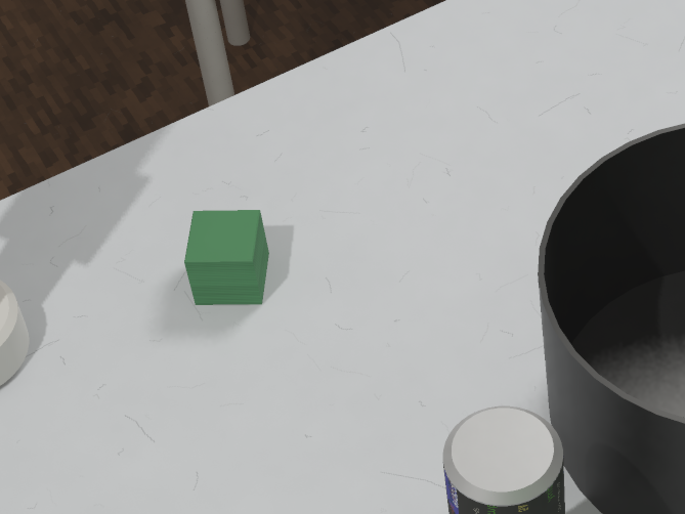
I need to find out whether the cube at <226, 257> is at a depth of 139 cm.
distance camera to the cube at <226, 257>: 104.7 cm
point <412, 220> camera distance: 110.3 cm
